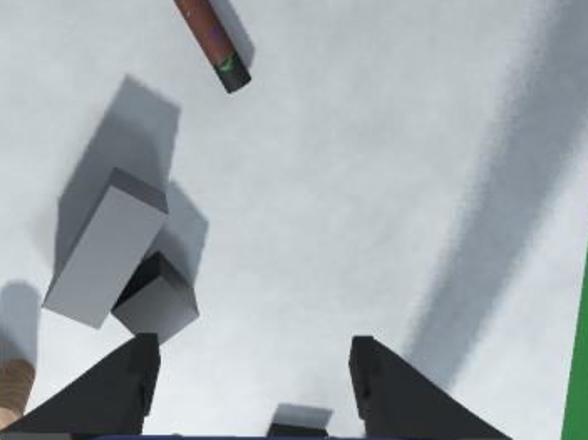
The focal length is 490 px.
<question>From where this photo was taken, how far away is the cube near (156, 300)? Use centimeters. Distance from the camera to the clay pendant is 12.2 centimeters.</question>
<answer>24.7 centimeters.</answer>
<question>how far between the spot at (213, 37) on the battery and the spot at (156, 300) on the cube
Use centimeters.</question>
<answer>13.2 centimeters.</answer>
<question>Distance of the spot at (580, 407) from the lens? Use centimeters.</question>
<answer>186.3 centimeters.</answer>
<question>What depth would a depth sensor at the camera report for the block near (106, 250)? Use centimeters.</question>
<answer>22.9 centimeters.</answer>
